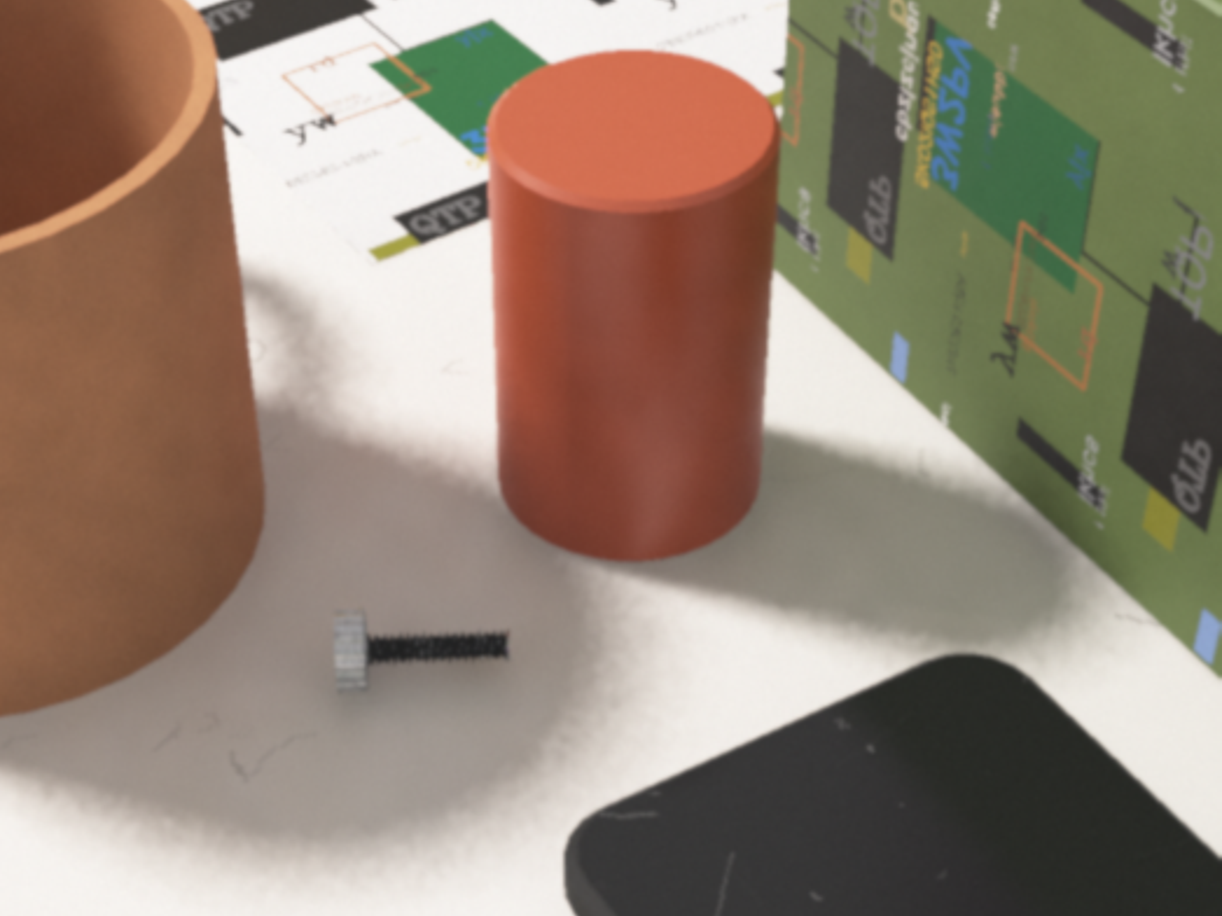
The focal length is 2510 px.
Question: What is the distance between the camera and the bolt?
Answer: 36.3 cm

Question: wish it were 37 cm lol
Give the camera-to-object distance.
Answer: 36.3 cm

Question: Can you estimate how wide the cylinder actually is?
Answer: 4 cm

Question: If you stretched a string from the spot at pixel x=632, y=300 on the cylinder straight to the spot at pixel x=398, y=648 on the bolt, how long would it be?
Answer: 6 cm

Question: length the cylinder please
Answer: 7.6 cm

